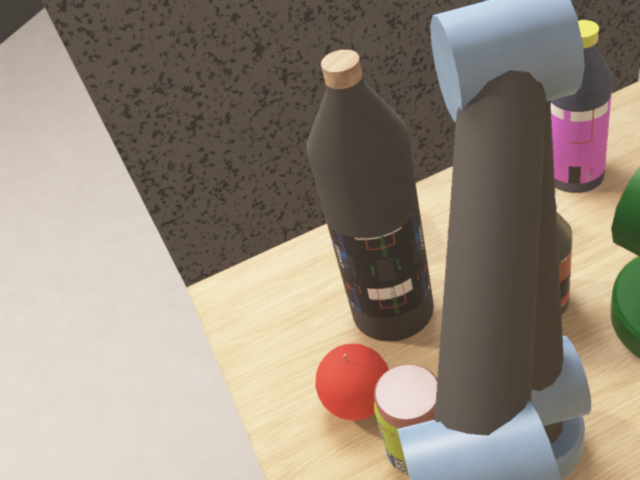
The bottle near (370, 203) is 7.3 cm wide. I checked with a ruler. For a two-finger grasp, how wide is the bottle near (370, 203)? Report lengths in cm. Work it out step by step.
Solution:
Physical span ≈ 7.3 cm, as given
Answer: 7.3 cm
